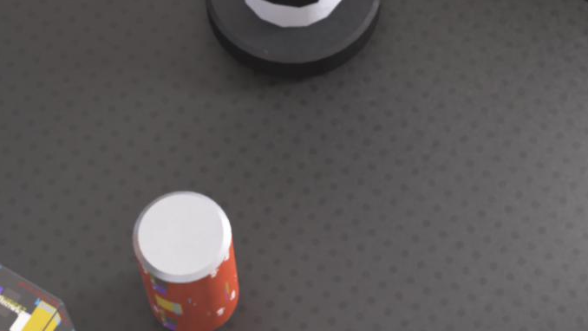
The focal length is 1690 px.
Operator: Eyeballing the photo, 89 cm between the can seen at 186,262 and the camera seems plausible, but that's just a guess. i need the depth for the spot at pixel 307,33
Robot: 129.5 cm.
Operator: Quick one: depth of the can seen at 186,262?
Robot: 113 cm.
